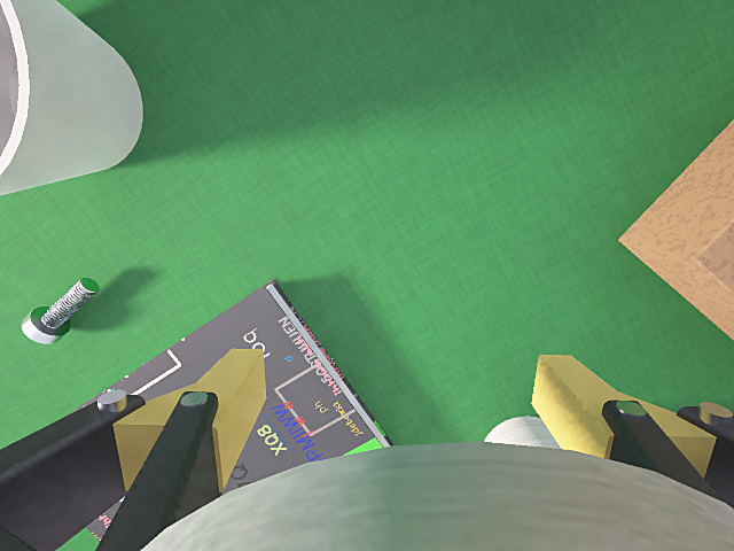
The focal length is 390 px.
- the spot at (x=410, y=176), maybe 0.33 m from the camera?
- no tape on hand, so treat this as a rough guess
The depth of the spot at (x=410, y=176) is 0.19 m.
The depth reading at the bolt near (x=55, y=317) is 0.2 m.
